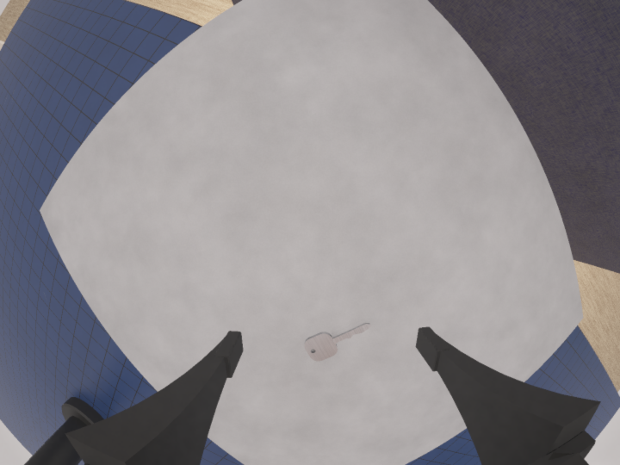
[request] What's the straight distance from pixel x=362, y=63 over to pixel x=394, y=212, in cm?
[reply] approximately 12 cm
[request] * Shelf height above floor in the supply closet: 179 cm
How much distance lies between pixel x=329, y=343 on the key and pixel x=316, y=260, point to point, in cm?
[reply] approximately 7 cm
